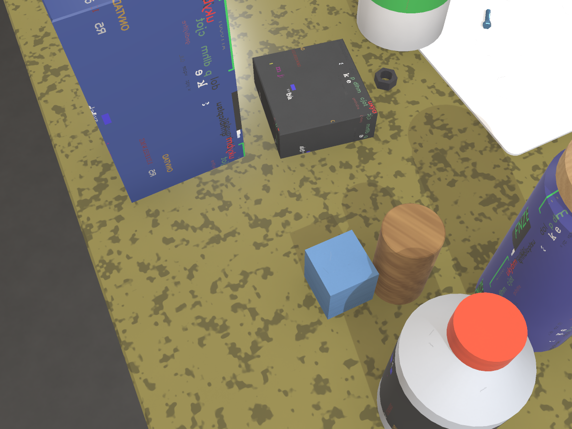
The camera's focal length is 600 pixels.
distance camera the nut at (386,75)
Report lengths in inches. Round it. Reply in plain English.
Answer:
Somewhere near 19 inches.
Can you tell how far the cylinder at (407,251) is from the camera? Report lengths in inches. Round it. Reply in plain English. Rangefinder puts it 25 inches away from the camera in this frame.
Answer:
That's 25 inches.
